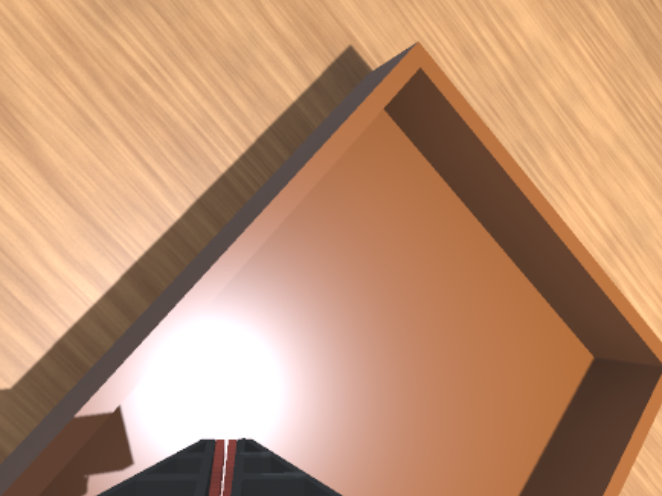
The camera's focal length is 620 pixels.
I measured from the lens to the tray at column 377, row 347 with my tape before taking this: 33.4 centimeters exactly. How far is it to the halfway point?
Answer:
It works out to 16.7 centimeters.
